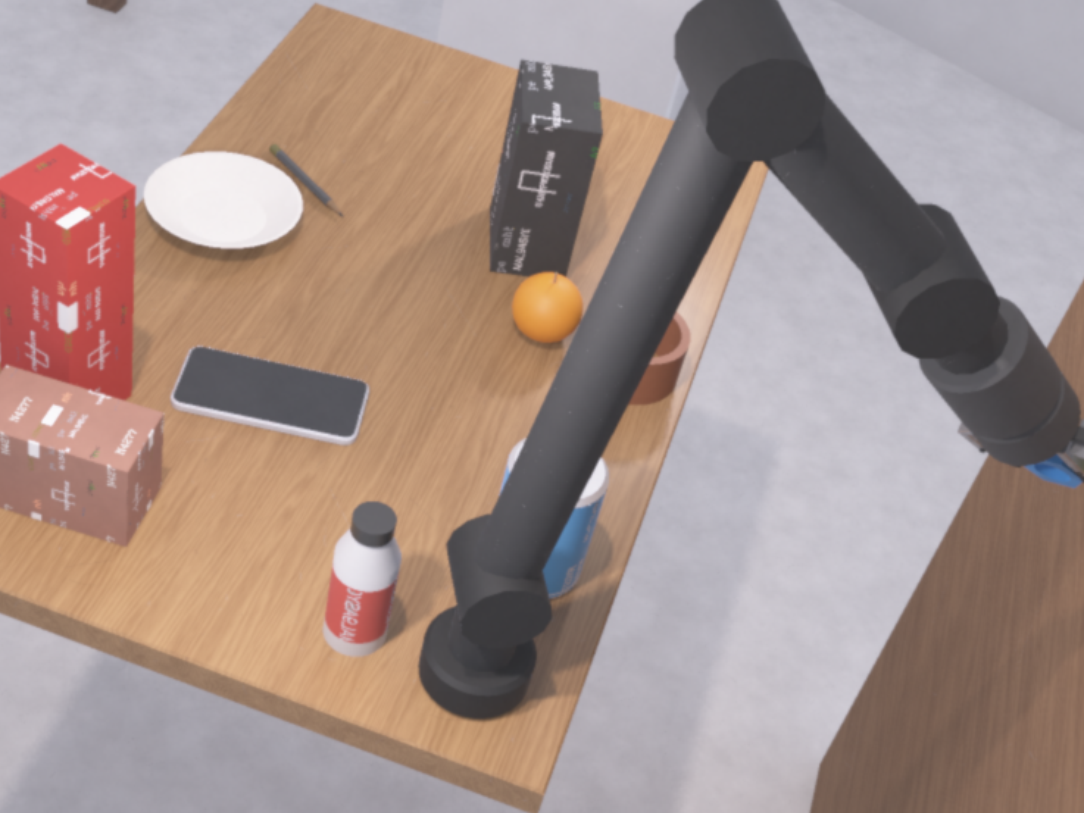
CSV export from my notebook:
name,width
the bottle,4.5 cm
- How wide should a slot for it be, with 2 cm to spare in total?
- 6.5 cm
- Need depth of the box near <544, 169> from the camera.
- Approximately 140.7 cm
